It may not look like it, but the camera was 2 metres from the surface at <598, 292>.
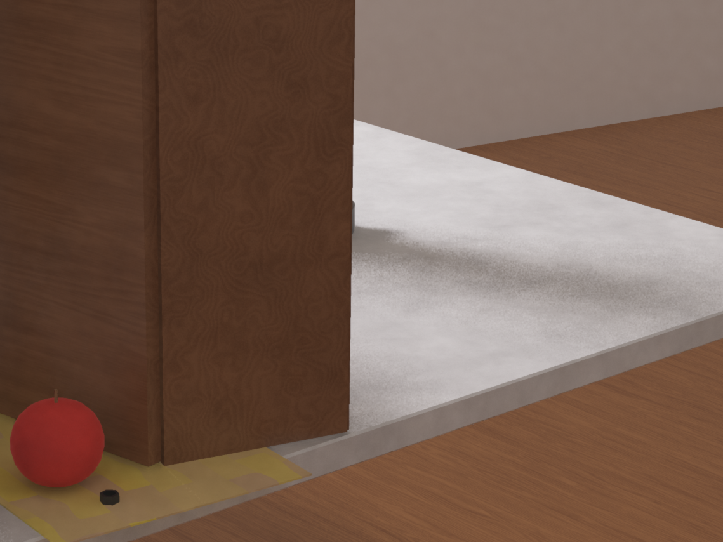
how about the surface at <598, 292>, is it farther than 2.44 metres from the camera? Nope
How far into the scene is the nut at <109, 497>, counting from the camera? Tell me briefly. Depth: 1.53 metres.
